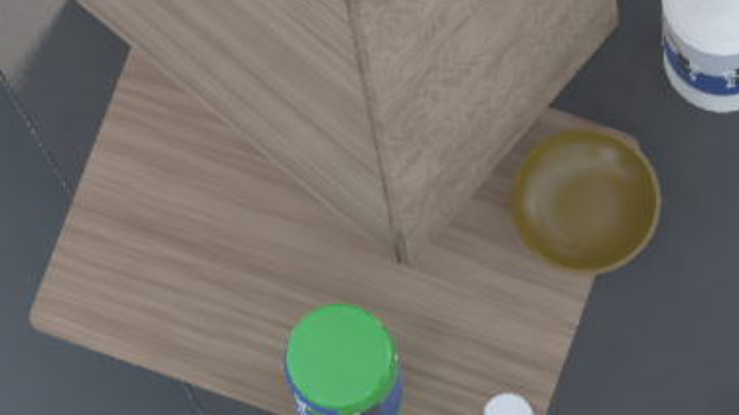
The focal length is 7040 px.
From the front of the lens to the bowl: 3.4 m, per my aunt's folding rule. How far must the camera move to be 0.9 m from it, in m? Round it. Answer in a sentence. Going by the figure you gave, it's 2.5 m.
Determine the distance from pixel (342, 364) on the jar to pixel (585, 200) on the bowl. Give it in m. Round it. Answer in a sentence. I get 0.2 m.
